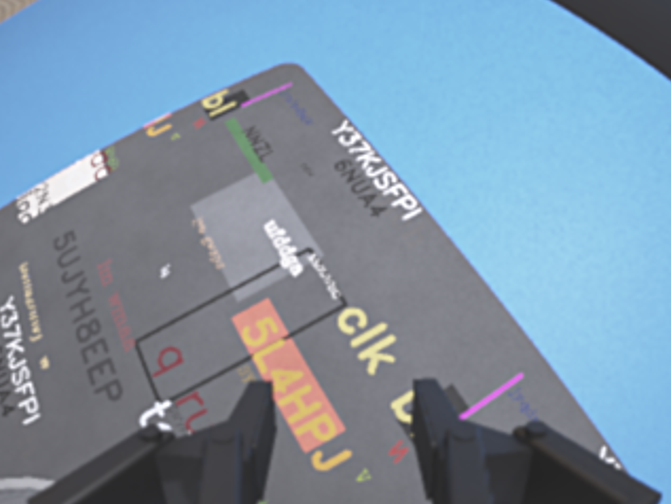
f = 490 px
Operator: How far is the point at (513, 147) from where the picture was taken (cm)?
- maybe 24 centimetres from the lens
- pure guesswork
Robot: 24.6 centimetres
